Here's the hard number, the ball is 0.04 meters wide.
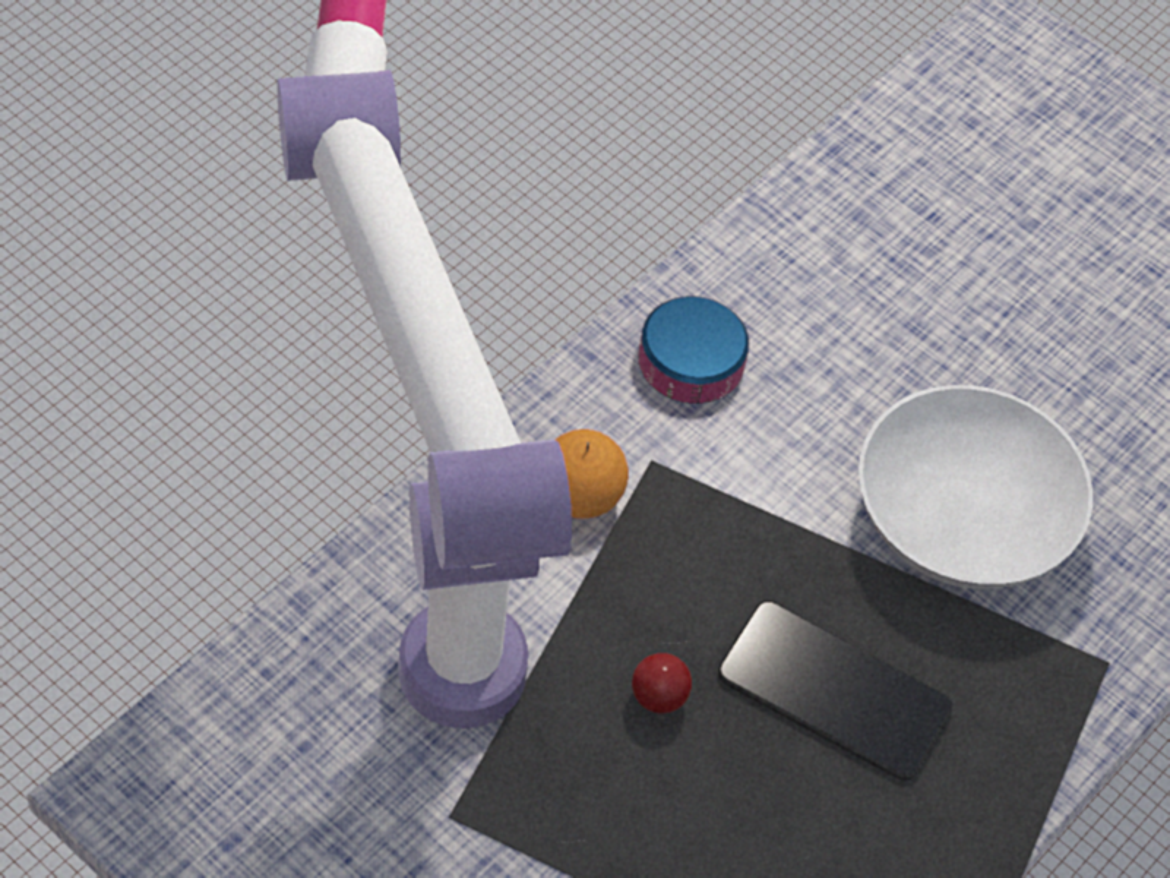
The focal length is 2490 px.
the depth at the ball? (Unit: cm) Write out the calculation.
Actual span = 4.0 cm (from the question)
Endpoints: (640, 662), (682, 703)
Span in pixels = sqrt((682 - 640)^2 + (703 - 662)^2) = 59 px
Distance from the camera = focal length * actual span / span in pixels = 2490 * 4.0 / 59 = 168.8 cm
